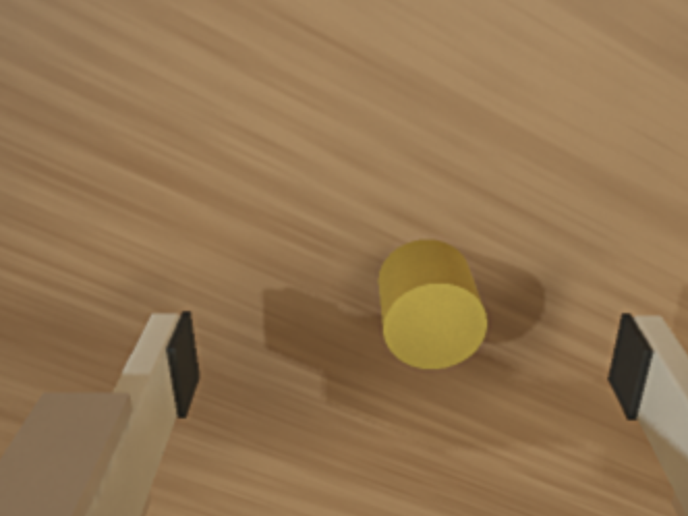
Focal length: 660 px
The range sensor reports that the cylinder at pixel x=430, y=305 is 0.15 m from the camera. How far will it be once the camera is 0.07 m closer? That comes to 0.08 m.
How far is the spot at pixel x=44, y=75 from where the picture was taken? The camera is 0.145 m from the spot at pixel x=44, y=75.
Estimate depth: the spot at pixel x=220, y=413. 0.193 m.
